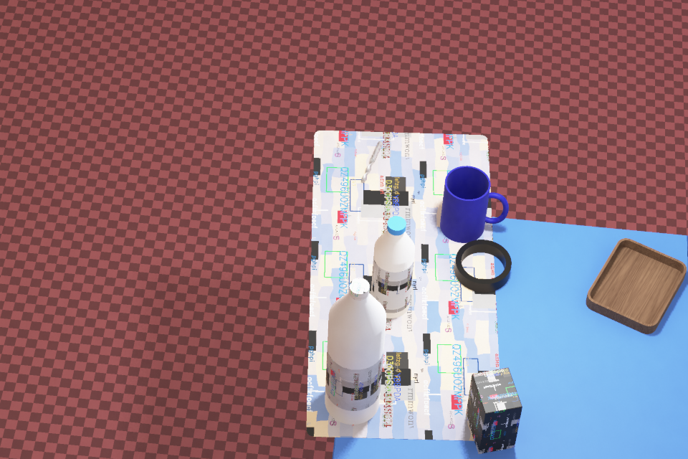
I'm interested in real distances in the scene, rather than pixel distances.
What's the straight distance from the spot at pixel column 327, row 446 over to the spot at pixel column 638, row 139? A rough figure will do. The vector from the spot at pixel column 327, row 446 to the spot at pixel column 638, row 139 has a length of 4 feet.
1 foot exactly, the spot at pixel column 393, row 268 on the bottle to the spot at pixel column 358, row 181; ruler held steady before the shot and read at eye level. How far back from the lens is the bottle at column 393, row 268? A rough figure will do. The bottle at column 393, row 268 sits 9 feet from the camera.
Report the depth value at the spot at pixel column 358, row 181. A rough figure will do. The distance between the lens and the spot at pixel column 358, row 181 is 10 feet.
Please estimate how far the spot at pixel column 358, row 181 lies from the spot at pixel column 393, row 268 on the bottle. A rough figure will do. Measured in 3D, the distance from the spot at pixel column 393, row 268 on the bottle to the spot at pixel column 358, row 181 is 1 foot.
